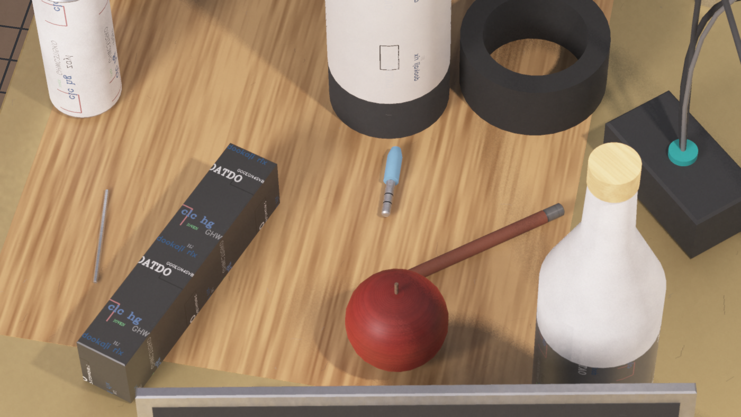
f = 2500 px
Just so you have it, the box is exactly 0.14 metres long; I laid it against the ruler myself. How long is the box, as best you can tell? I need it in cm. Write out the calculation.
Physical size ≈ 14.0 cm (from the question)
There's nothing to calculate: the length is 14.0 cm.
